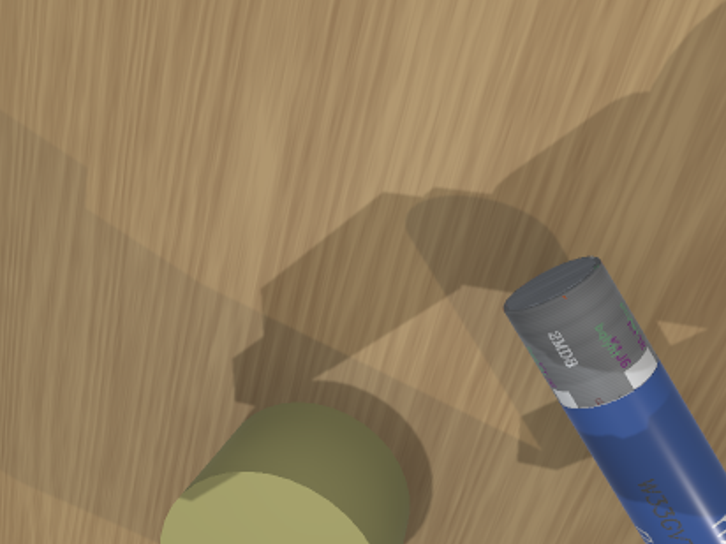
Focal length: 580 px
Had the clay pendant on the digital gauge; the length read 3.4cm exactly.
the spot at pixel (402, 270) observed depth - 13.4cm
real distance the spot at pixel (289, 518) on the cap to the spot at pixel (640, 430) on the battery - 7.1cm
